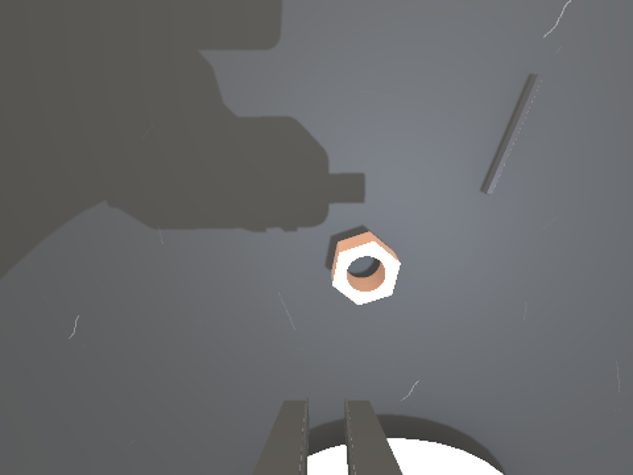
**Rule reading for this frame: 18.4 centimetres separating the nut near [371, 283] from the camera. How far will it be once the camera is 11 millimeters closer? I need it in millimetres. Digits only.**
173

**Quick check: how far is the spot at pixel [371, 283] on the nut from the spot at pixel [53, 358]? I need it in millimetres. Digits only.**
208

